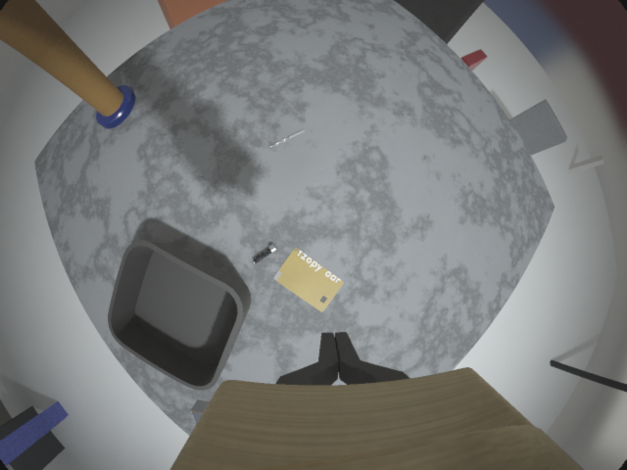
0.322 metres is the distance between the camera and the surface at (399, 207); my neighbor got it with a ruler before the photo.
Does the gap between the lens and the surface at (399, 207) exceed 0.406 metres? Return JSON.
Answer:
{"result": false}
